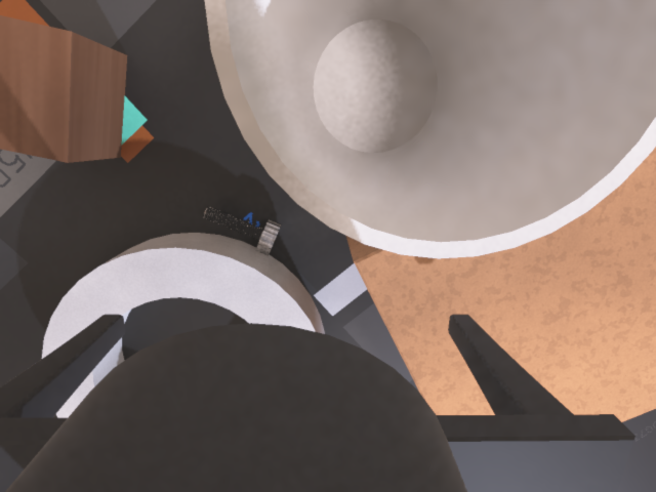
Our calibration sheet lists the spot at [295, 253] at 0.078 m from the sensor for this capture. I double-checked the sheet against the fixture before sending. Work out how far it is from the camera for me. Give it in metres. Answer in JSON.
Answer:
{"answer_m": 0.078}
